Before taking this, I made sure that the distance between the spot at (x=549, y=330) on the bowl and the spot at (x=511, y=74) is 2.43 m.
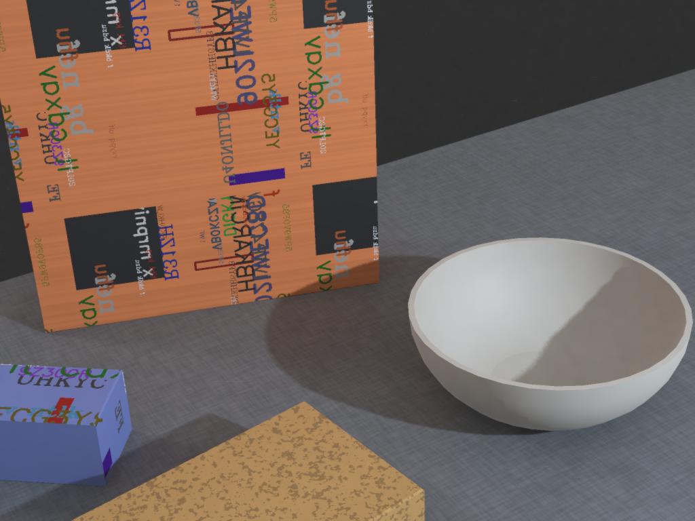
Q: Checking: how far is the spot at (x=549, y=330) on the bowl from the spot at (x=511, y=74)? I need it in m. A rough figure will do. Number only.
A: 2.43
